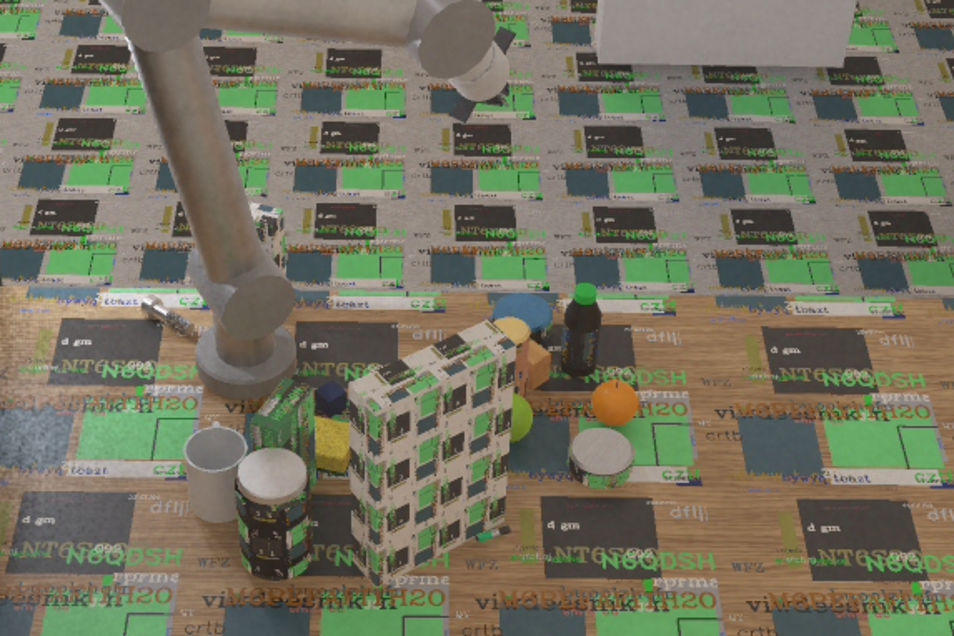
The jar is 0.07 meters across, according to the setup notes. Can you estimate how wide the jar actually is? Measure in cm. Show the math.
True span ~ 7.0 cm (as stated)
There's nothing to calculate: the width is 7.0 cm.
